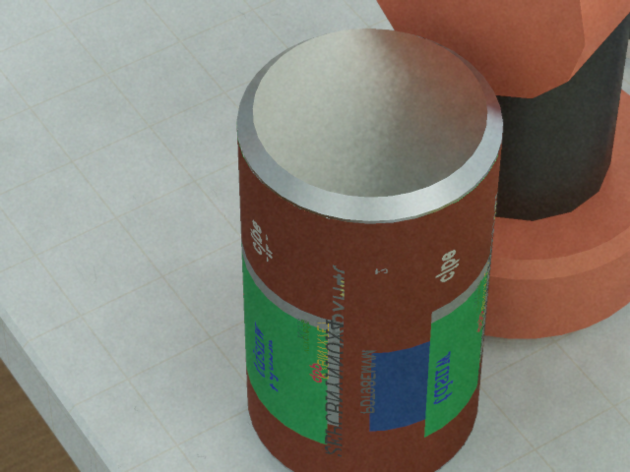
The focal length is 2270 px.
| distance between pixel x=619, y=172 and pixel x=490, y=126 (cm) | 11.6 |
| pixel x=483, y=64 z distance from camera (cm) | 59.4 |
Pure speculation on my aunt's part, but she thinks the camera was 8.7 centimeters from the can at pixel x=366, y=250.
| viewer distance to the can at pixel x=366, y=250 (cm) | 55 |
